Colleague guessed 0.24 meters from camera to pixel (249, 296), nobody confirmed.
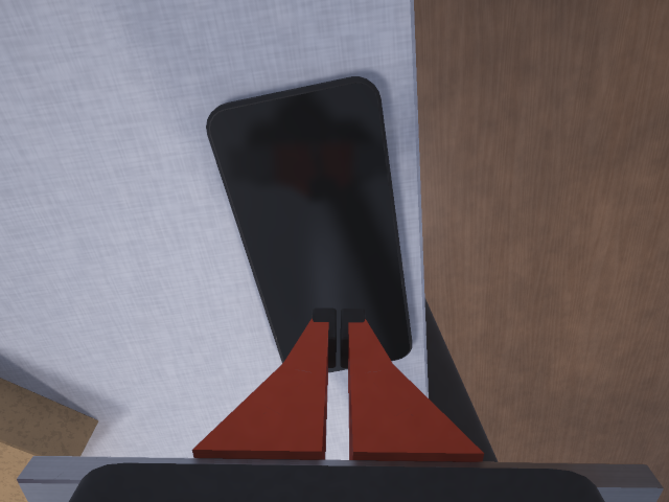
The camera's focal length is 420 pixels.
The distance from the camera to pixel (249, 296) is 0.227 meters.
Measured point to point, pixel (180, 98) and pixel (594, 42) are 0.997 meters apart.
